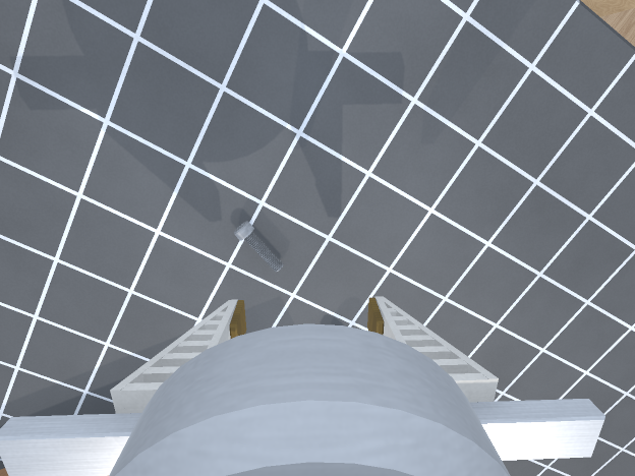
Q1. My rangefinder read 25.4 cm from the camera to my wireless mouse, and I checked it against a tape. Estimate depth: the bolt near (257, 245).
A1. 14.9 cm

